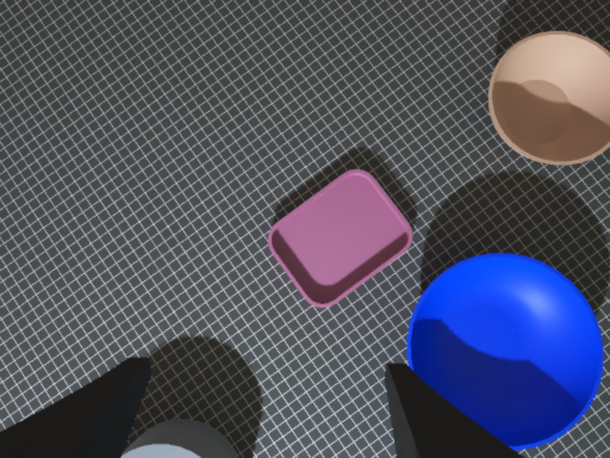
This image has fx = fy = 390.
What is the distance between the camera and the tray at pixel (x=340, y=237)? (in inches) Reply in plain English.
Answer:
Approximately 13.9 in.
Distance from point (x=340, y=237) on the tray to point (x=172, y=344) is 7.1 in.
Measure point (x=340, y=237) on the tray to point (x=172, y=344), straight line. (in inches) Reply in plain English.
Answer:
7.1 in
